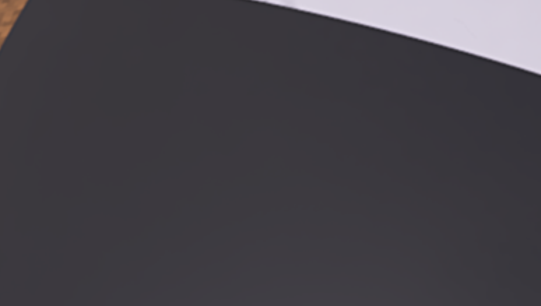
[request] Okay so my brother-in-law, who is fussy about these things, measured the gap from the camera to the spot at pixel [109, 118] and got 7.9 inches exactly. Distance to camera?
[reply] It's 7.9 inches.
